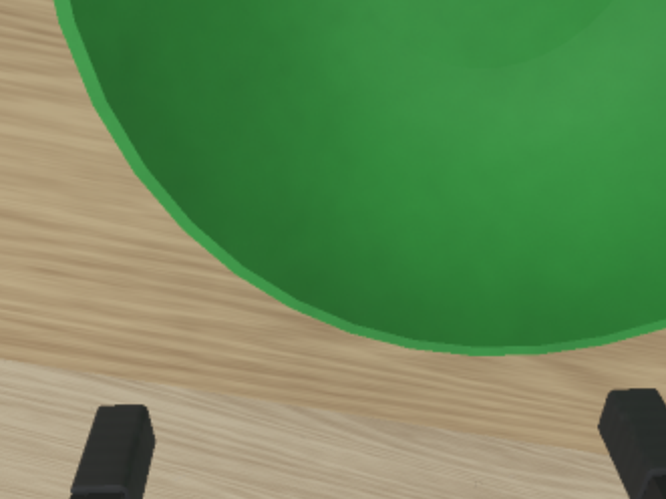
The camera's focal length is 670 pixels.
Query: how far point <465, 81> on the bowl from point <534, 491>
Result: Just about 7.5 in.
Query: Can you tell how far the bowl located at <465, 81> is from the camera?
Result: Roughly 7.2 in from the viewpoint.
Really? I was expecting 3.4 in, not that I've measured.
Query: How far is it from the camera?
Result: 7.2 in, roughly.
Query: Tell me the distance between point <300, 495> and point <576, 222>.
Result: That's roughly 7 in.
